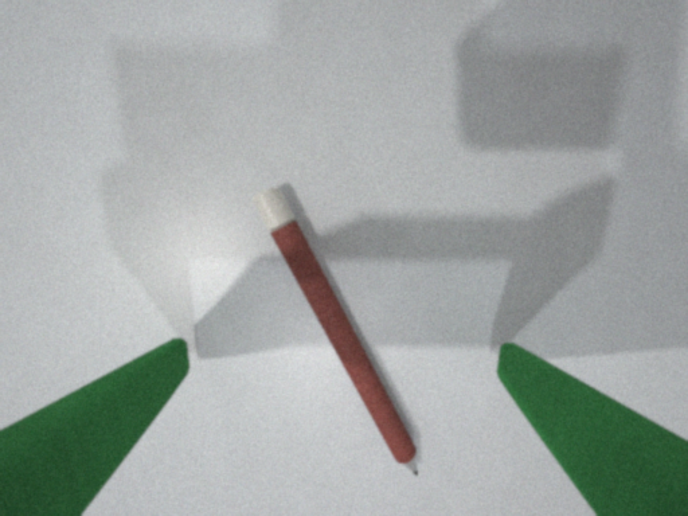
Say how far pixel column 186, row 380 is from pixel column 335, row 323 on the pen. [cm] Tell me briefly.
6 centimeters or so.

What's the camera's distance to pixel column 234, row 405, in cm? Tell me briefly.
Around 12 centimeters.

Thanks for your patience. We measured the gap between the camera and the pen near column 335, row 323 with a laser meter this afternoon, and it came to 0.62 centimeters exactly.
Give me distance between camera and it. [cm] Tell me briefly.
0.62 centimeters can't be right. It looks like about 10 centimeters.

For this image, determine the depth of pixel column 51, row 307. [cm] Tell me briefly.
The camera is 11 centimeters from pixel column 51, row 307.

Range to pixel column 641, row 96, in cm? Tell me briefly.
Around 9 centimeters.

